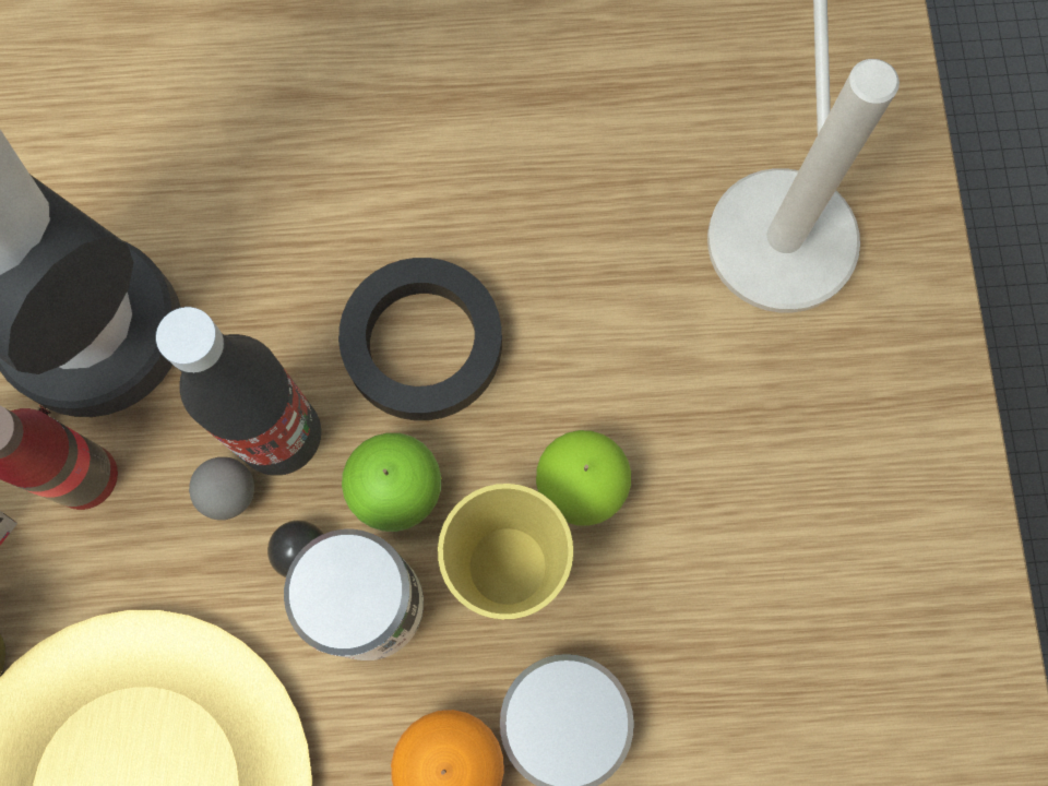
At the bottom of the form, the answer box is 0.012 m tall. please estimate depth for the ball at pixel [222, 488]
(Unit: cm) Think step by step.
Physical span ≈ 4.2 cm
Edge pixels: (198, 511), (244, 465)
Span in pixels = √((244 - 198)² + (511 - 465)²) = 65 px
Focal length ≈ 1150 px
Distance from the camera = focal length × physical span / span in pixels = 1150 × 4.2 / 65 = 74.3 cm
